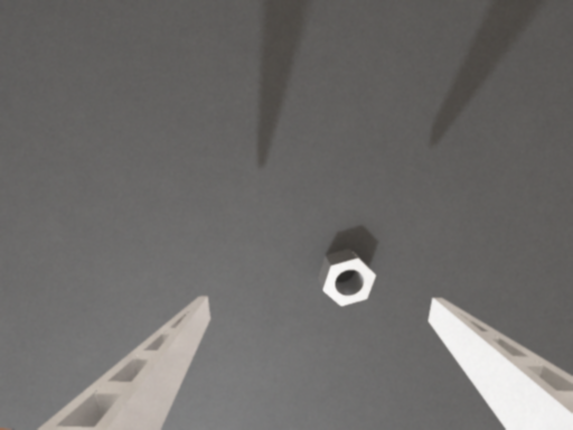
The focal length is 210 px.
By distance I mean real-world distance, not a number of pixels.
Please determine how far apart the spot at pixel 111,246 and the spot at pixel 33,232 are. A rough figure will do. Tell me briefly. 5 cm
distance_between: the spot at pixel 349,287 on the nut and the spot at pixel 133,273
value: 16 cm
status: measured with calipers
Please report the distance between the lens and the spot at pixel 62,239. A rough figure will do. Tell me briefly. Depth: 15 cm.
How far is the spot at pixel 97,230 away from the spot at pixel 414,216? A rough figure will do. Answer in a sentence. It comes to 23 cm.
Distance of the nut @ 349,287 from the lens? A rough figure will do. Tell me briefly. 16 cm.
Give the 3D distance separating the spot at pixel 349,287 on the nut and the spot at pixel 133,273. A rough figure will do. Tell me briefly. 16 cm
